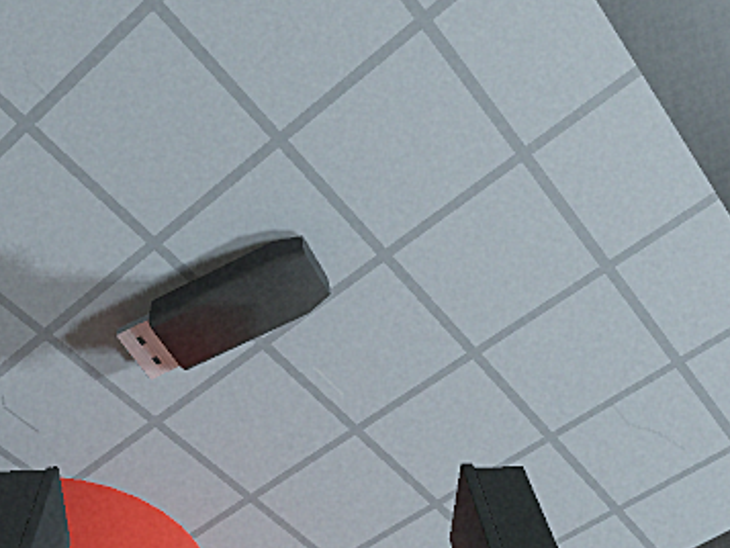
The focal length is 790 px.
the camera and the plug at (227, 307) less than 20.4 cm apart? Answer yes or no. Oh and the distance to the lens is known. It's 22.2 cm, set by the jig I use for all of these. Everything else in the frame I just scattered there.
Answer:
No
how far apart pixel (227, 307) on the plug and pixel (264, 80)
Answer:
6.4 cm
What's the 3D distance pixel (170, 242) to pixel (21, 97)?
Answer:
5.6 cm
